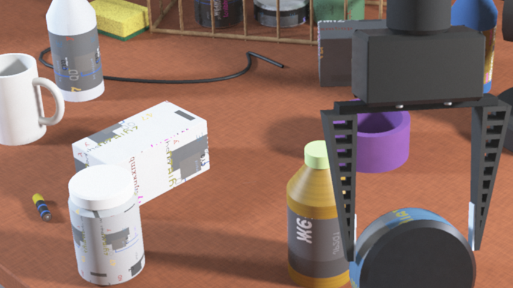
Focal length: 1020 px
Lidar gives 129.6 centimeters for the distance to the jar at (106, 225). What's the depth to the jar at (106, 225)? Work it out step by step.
Depth: about 129.6 cm (as stated)
No estimate is needed, so the answer is 129.6 cm.
